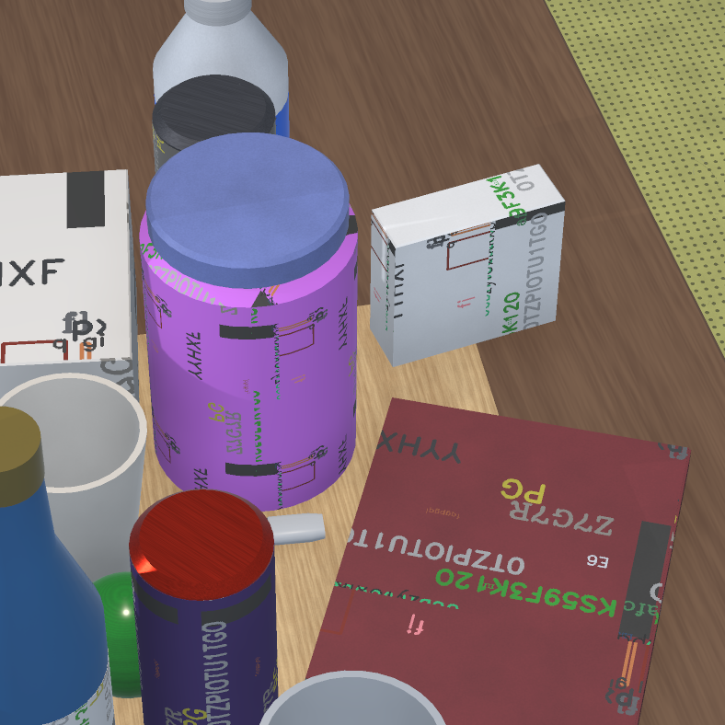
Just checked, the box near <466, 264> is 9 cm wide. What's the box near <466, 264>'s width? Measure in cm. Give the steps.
Actual size = 9.0 cm (as stated)
So the width is 9.0 cm.
